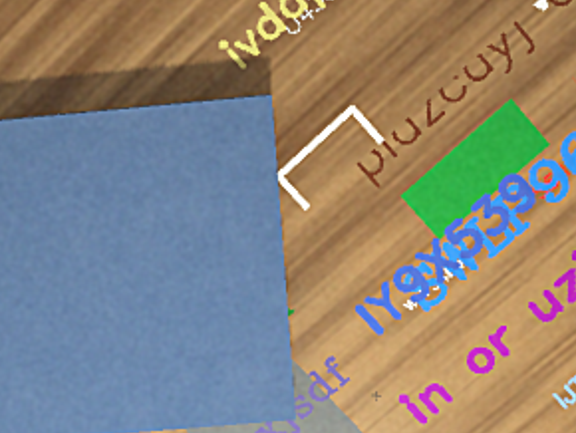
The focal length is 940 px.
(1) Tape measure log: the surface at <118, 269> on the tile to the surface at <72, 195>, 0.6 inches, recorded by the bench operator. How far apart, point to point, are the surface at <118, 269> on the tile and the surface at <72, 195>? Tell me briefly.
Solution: 0.6 inches, as you mentioned.
